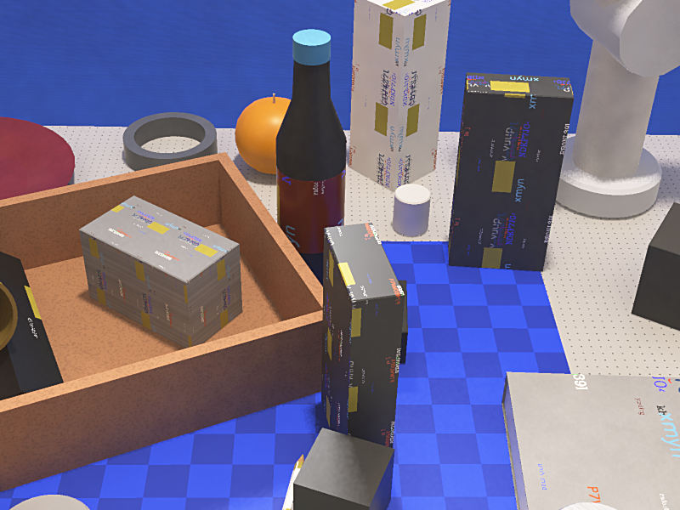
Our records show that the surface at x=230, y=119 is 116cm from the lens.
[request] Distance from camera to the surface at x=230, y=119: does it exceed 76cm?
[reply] Yes.
